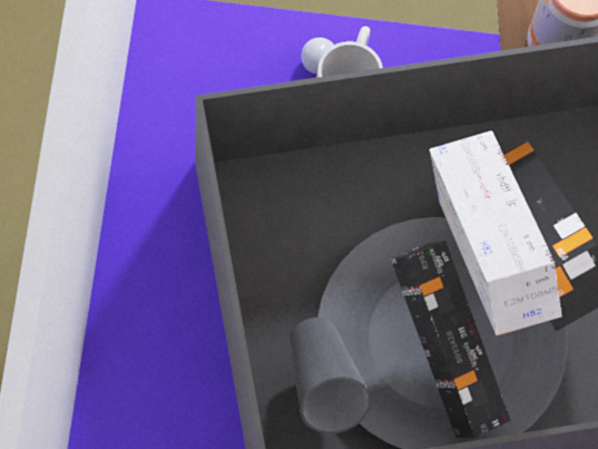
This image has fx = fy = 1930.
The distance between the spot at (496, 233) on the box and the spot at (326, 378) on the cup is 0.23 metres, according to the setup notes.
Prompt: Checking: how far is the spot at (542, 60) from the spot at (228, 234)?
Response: It comes to 0.39 metres.

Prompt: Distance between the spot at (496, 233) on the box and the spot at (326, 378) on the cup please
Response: Based on your figure, 0.23 metres.

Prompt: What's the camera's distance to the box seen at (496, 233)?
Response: 1.89 metres from the camera.

